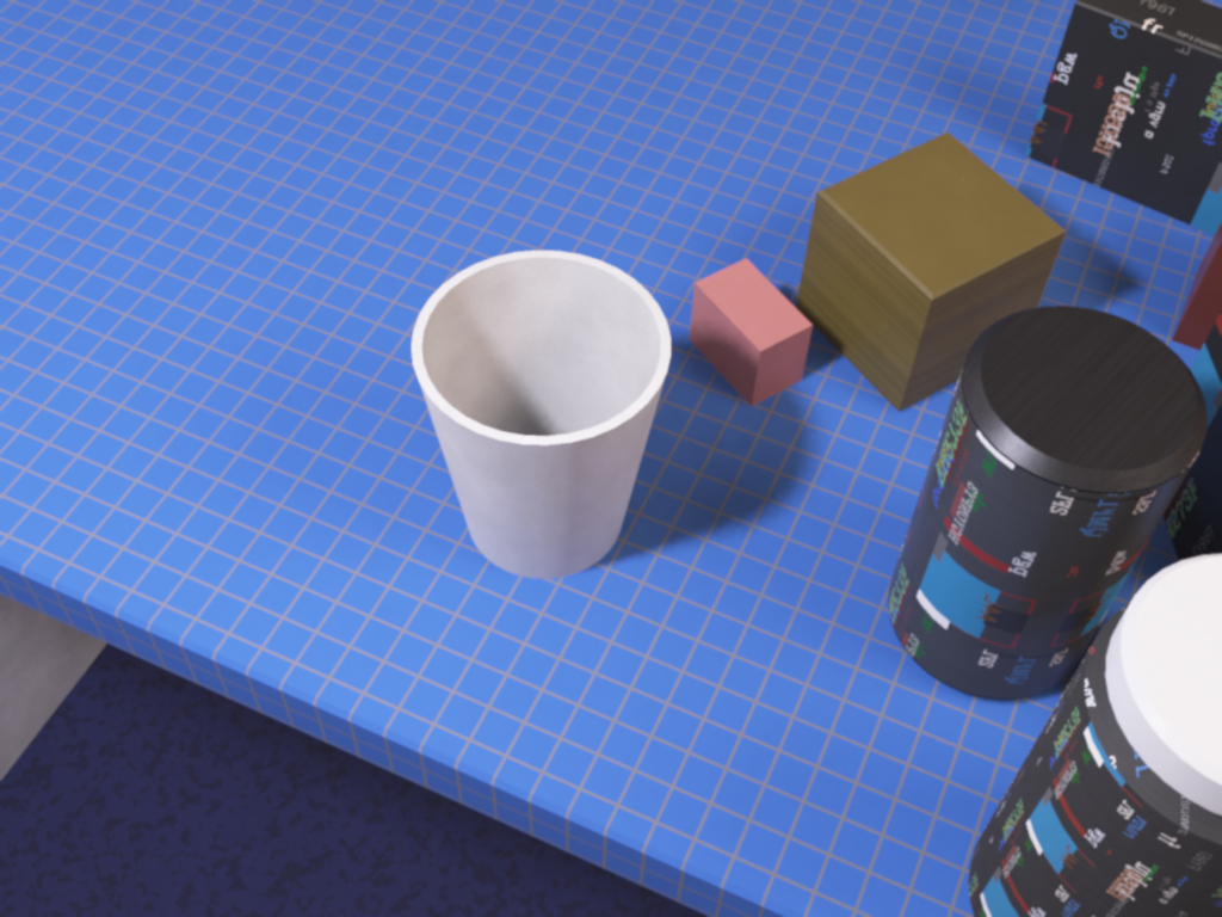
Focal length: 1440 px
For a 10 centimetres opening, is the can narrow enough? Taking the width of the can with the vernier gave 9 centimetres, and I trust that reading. Yes
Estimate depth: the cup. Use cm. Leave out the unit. 69
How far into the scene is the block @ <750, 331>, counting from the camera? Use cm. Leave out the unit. 72
